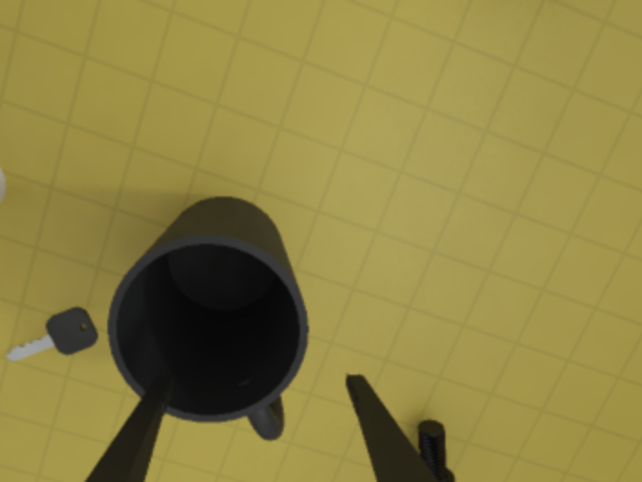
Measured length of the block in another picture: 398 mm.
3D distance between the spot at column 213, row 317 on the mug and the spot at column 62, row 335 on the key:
91 mm
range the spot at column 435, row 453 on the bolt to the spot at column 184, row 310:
171 mm
